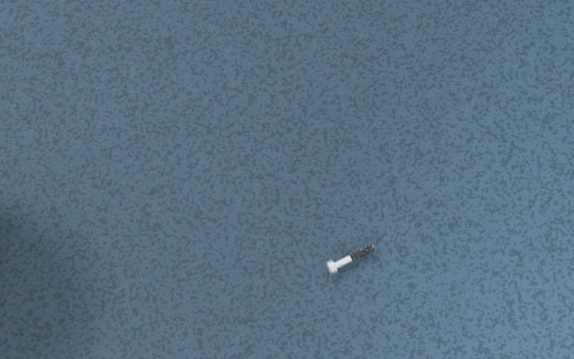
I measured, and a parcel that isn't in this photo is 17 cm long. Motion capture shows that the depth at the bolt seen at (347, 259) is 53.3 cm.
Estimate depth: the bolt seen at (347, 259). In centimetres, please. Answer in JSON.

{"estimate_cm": 53.3}

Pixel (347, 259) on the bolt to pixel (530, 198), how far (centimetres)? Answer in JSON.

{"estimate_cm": 7.4}

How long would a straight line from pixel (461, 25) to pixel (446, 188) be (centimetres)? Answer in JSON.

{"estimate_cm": 7.4}

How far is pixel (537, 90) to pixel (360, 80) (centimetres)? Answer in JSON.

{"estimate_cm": 7.1}

